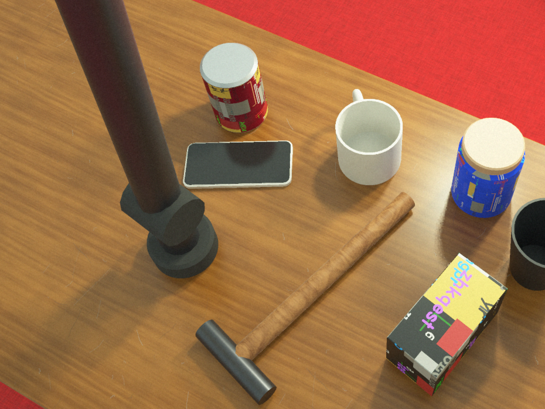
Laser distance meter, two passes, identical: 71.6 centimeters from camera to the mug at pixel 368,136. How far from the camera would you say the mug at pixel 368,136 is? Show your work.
Distance = 71.6 cm (given)
No estimate is needed, so the answer is 71.6 cm.
